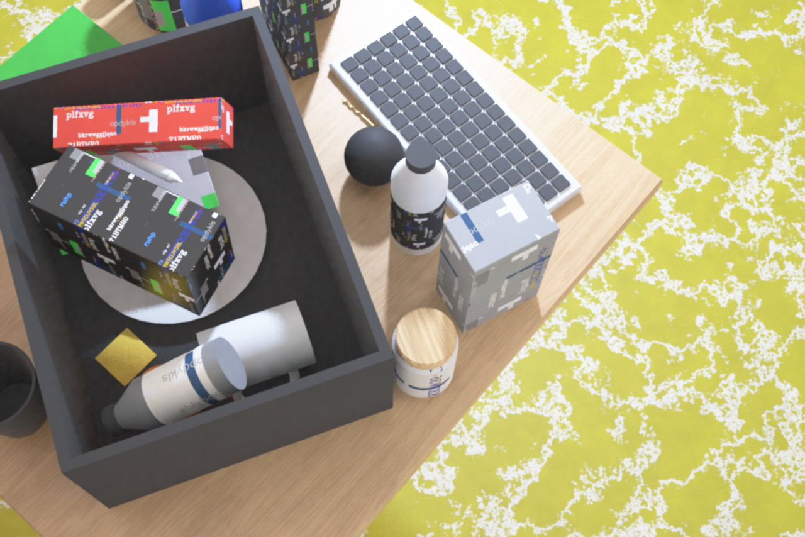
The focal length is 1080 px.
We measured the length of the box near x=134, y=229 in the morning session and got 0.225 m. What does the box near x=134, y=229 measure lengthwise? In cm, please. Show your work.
Physical size ≈ 22.5 cm (given)
Answer: 22.5 cm
